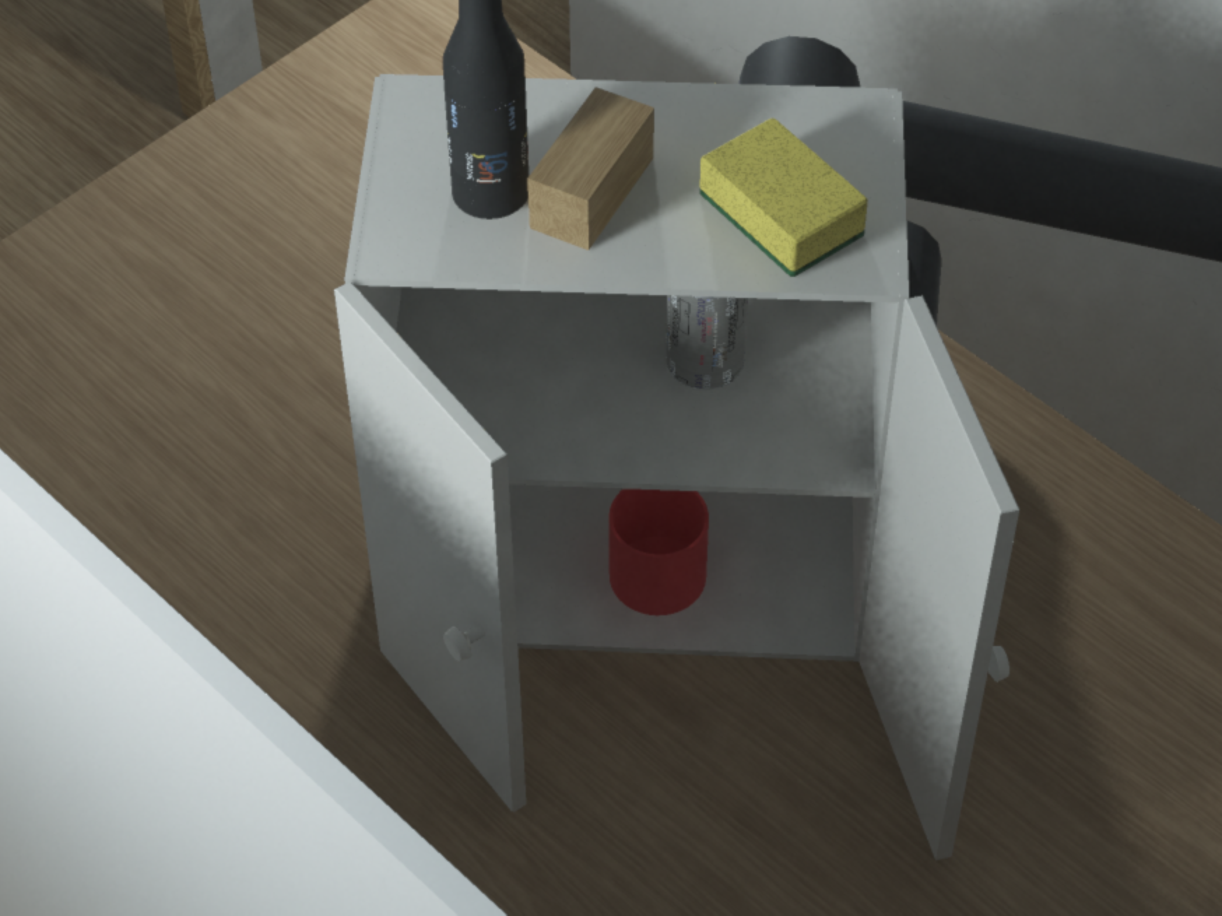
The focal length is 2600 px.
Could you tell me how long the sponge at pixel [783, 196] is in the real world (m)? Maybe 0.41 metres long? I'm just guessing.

0.12 metres

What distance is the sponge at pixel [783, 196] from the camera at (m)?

1.93 metres

